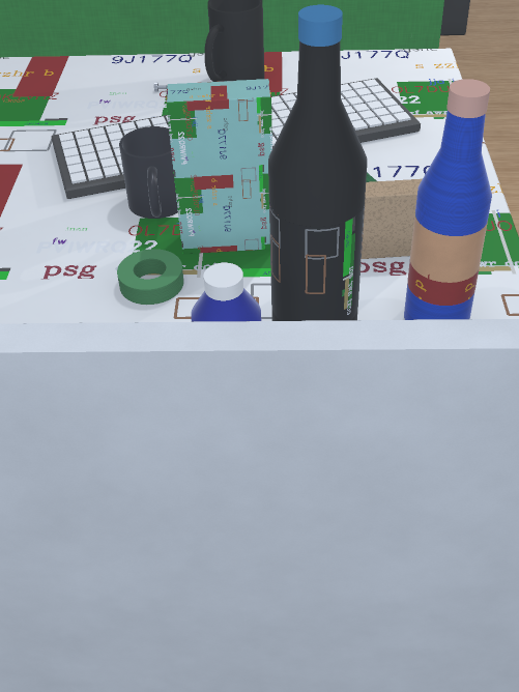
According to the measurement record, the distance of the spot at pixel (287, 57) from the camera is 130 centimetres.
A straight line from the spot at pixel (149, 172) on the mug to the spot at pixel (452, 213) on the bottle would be 36 centimetres long.
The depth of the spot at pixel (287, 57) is 130 centimetres.
